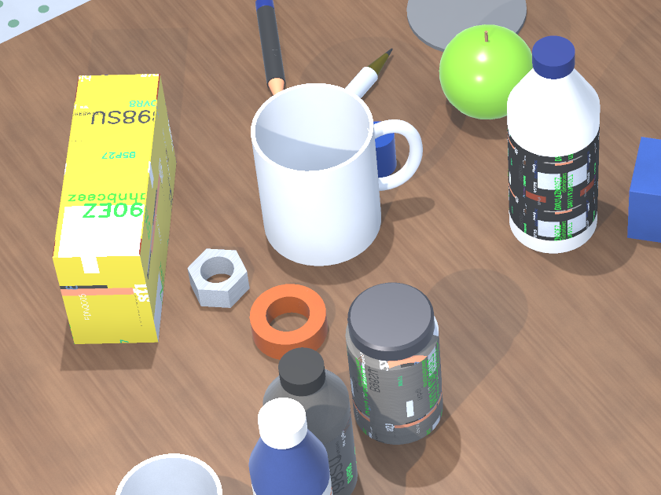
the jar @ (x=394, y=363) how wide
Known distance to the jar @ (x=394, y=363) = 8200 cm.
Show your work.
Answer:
8200 cm can't be right, so I'll go by the picture.
Distance from the camera ≈ 156.8 cm
Endpoints: (349, 366), (440, 361)
Size in pixels = √((440 - 349)² + (366 - 361)²) = 91 px
Focal length ≈ 2310 px
Real size = distance from the camera · size in pixels / focal length = 156.8 · 91 / 2310 = 6.2 cm
